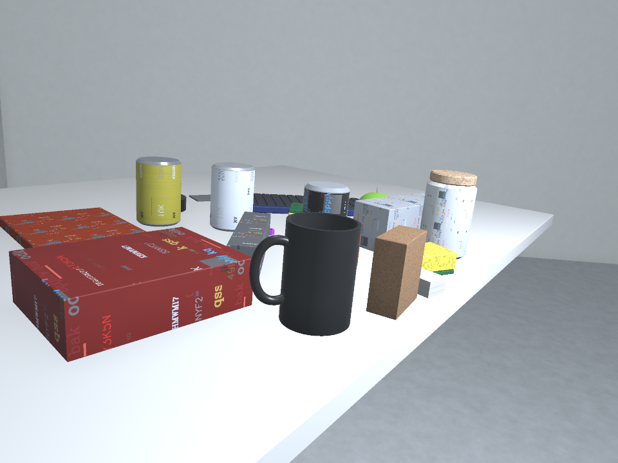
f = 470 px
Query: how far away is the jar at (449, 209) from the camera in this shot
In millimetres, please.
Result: ~733 millimeters.
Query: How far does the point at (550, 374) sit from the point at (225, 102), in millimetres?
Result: ~2894 millimeters.
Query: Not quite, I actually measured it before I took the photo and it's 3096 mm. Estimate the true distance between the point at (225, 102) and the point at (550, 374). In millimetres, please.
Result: 3096 millimeters.
